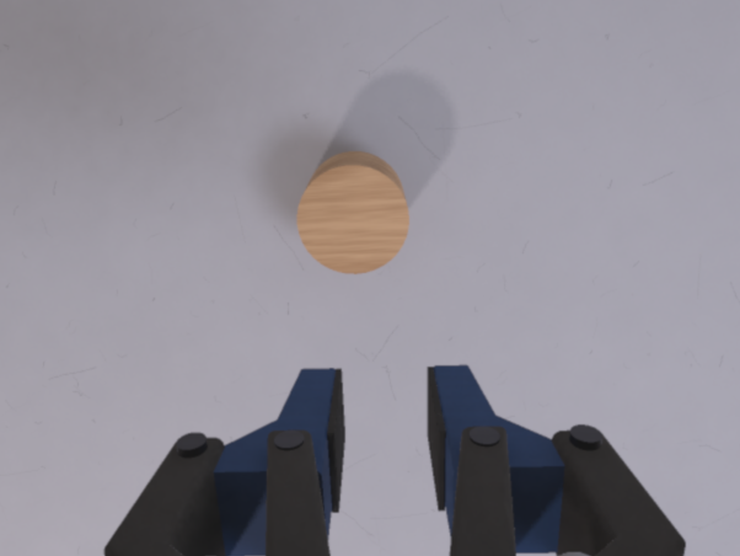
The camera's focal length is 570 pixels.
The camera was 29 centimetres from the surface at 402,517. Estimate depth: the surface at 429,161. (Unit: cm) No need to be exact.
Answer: 23 centimetres
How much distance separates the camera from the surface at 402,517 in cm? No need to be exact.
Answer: 29 centimetres
